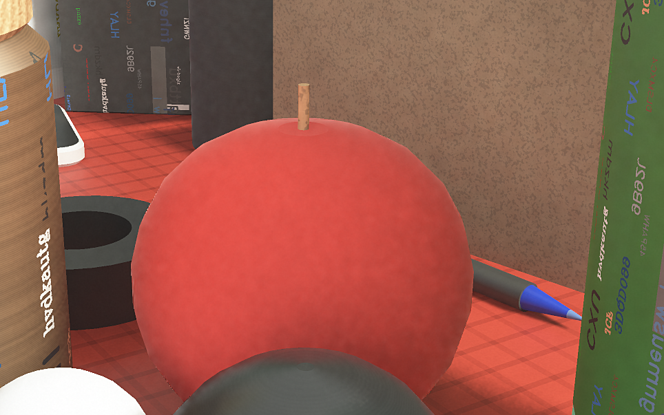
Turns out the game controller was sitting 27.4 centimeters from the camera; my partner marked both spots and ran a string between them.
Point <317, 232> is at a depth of 23.7 centimeters.
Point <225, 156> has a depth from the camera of 25.4 centimeters.
